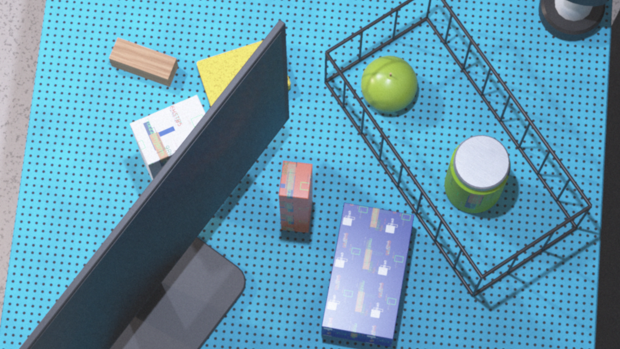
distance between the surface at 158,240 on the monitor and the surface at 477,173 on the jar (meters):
0.44
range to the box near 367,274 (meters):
2.23
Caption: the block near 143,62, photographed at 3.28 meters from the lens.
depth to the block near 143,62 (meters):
3.28
